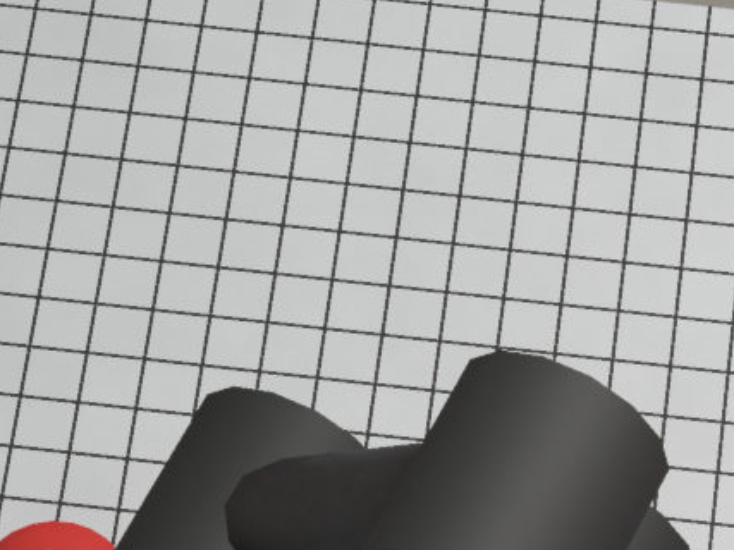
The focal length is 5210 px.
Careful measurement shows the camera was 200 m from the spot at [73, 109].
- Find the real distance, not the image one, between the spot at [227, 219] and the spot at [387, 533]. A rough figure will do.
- The distance is about 42 cm.
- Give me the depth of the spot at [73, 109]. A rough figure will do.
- 200 m can't be right. It looks like about 203 cm.
